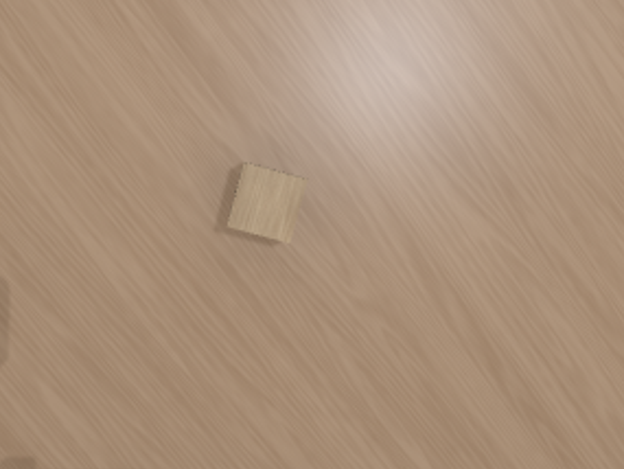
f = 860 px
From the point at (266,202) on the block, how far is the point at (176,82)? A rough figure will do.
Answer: Approximately 0.08m.
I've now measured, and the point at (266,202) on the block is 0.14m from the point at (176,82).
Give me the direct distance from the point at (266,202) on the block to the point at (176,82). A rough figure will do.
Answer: From what you told me, 0.14m.
